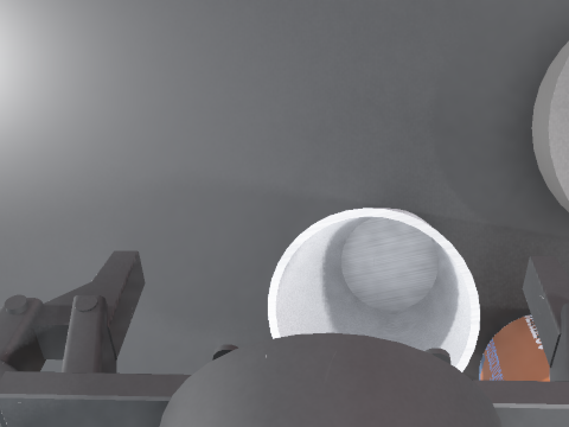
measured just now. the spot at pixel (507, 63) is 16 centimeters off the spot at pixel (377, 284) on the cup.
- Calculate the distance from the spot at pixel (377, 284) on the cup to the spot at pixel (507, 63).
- Straight line: 16 centimeters.
